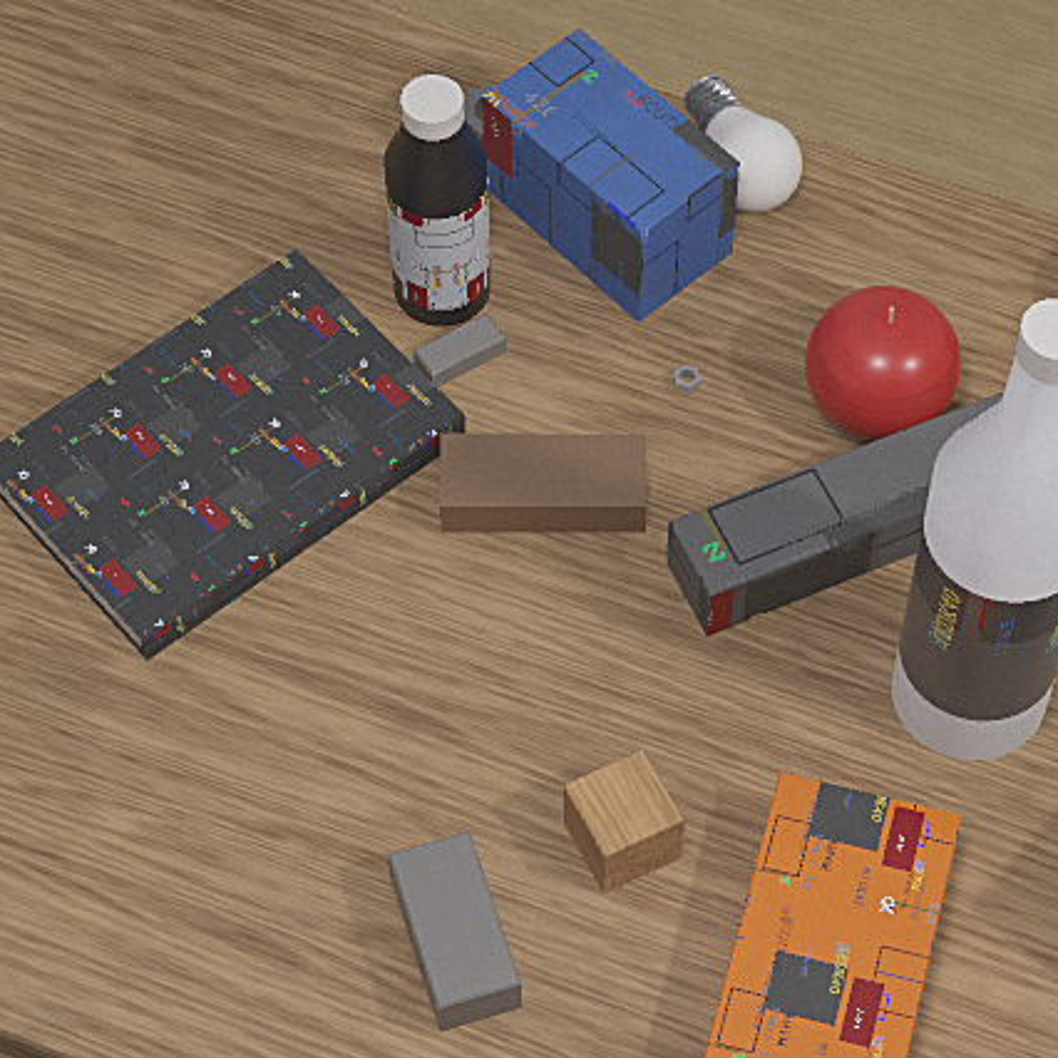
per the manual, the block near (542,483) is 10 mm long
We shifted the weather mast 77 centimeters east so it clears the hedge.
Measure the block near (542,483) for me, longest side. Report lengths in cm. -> 10 mm can't be right. It looks like about 10 centimeters.
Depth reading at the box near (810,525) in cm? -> 145 centimeters.
